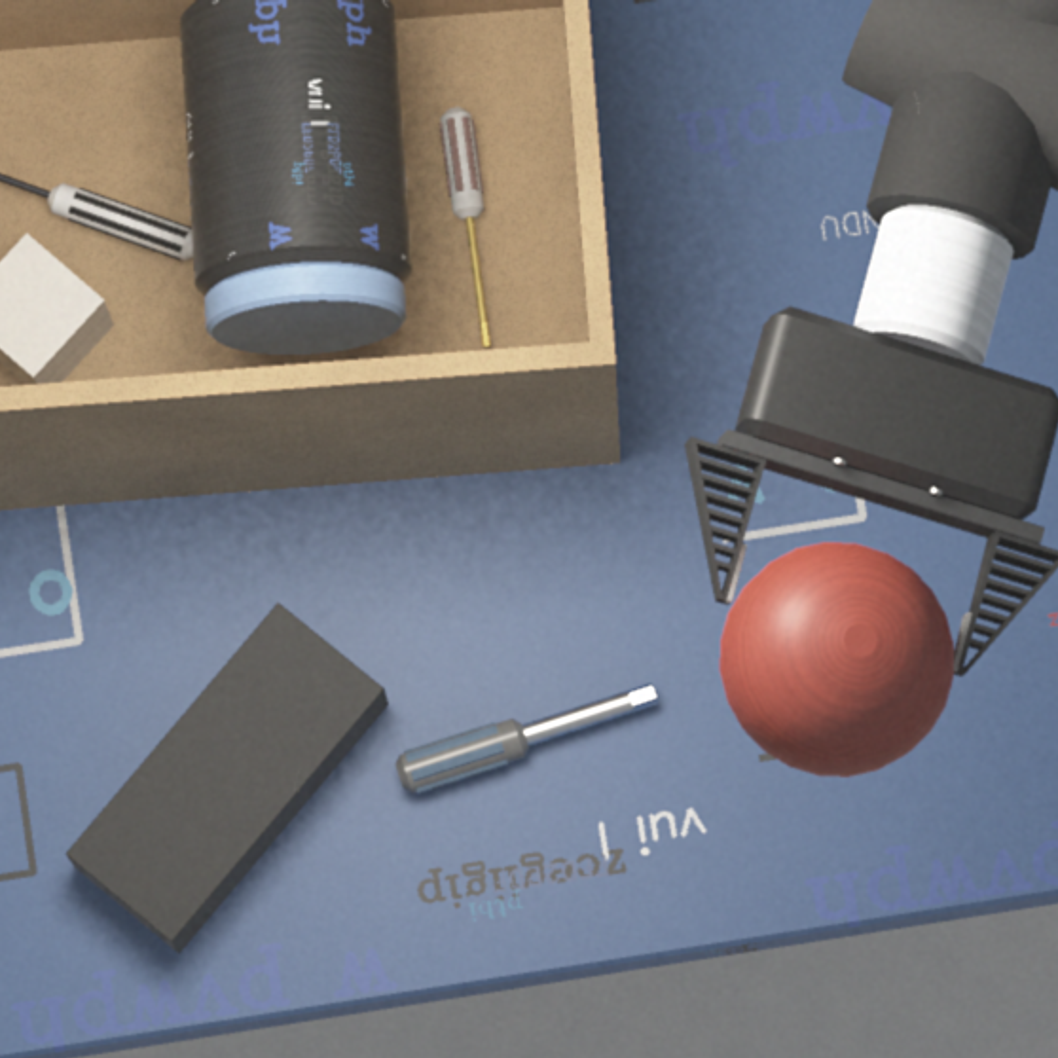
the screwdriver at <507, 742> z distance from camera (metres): 2.28
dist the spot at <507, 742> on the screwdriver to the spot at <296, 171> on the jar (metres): 0.25
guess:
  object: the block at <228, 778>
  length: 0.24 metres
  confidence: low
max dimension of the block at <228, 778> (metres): 0.13
